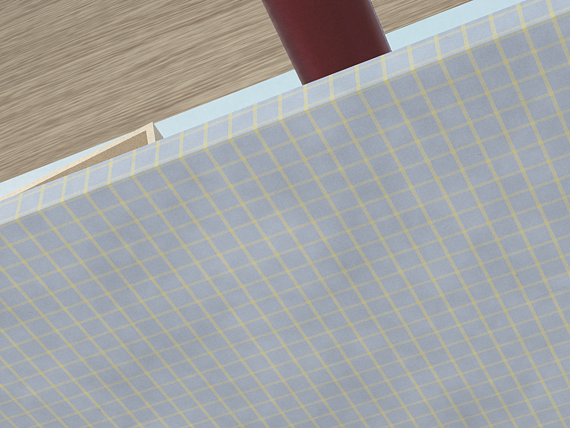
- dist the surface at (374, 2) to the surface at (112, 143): 188.7cm.
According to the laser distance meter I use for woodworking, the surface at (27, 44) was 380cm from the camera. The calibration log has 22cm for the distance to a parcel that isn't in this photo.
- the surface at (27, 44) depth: 380cm.
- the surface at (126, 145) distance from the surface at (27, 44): 243.1cm.
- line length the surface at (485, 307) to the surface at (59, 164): 110.2cm.
